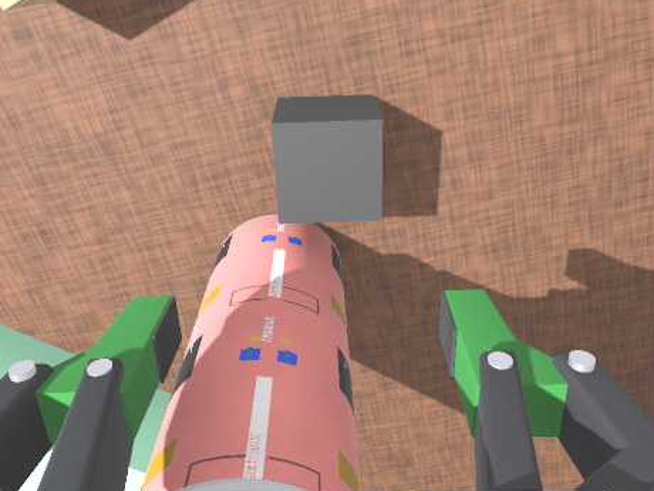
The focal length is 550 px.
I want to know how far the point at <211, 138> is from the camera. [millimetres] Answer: 212 millimeters
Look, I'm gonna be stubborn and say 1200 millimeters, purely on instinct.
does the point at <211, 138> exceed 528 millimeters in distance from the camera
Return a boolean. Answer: false
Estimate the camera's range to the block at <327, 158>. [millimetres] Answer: 180 millimeters
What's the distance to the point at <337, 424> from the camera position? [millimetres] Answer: 139 millimeters
